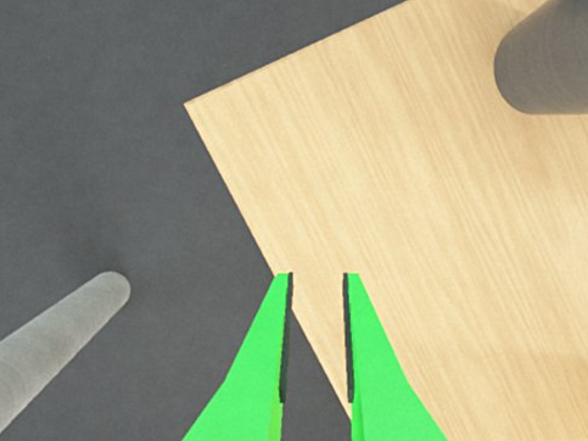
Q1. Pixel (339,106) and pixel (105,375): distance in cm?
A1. 106 cm.

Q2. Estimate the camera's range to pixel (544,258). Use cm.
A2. 24 cm.

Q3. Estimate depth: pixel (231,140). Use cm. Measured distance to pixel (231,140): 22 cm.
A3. 22 cm.

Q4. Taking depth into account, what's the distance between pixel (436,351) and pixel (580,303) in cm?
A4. 10 cm.

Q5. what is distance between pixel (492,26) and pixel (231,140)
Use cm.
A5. 16 cm.

